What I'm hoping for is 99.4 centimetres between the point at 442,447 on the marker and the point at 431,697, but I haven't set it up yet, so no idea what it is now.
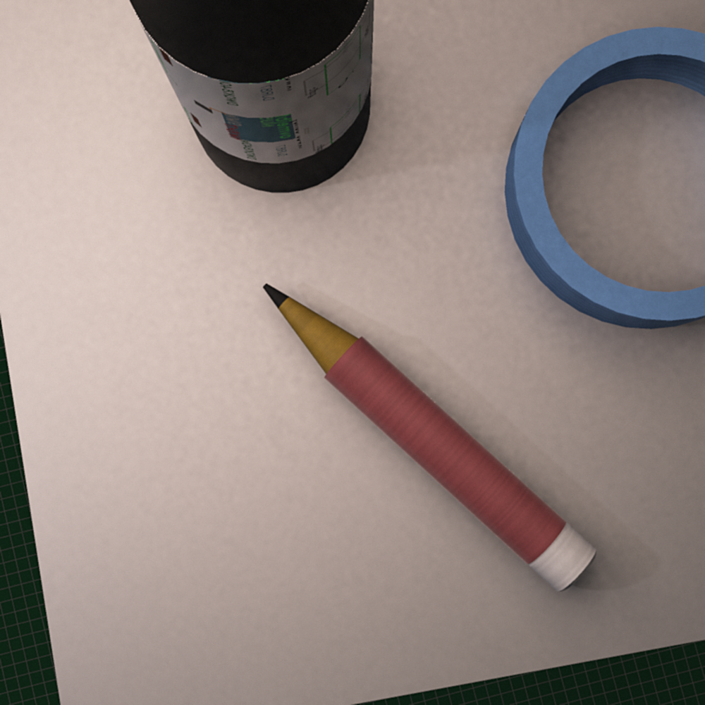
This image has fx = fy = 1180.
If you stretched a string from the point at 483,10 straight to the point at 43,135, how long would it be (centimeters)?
15.4 centimetres
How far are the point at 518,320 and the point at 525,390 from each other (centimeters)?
2.3 centimetres
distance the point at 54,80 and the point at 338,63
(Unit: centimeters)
14.6 centimetres
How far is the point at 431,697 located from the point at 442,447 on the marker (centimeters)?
132.7 centimetres
